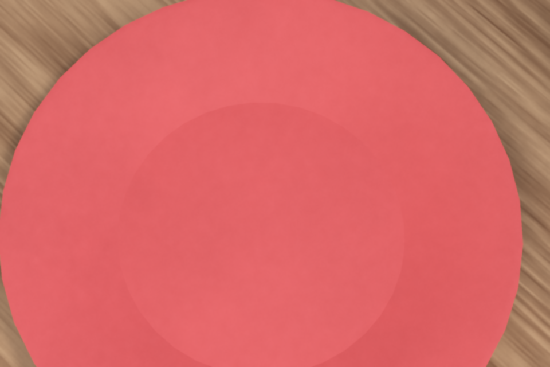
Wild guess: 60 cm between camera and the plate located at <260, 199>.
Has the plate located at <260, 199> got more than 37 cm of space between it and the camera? yes
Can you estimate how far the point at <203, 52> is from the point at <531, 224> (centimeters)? 16
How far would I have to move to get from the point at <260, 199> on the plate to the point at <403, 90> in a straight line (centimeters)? 8
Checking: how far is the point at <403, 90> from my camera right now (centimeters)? 47
